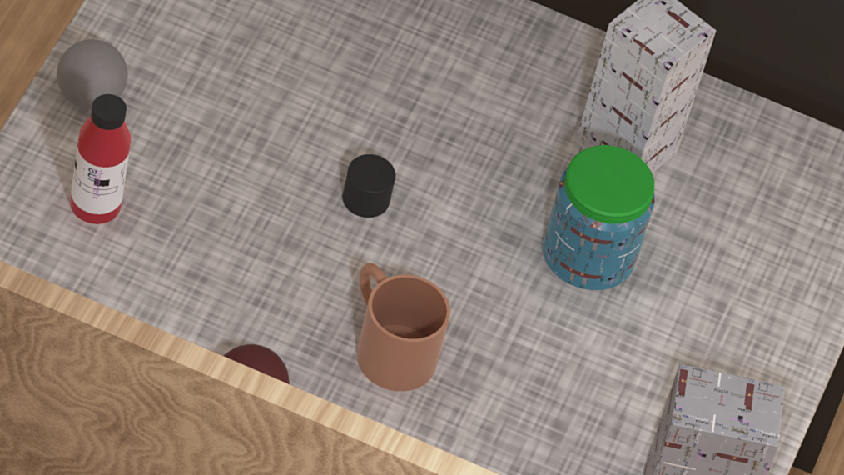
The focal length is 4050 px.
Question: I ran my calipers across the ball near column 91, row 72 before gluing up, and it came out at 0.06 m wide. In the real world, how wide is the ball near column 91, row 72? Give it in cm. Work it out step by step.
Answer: Physical size ≈ 6.0 cm, as given
There's nothing to calculate: the width is 6.0 cm.
